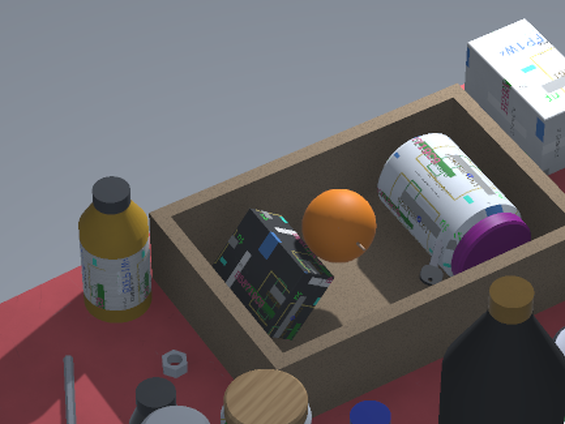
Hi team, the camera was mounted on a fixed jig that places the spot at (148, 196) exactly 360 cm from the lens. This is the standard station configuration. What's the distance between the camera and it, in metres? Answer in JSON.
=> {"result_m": 3.6}
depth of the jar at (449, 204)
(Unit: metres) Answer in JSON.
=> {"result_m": 2.21}
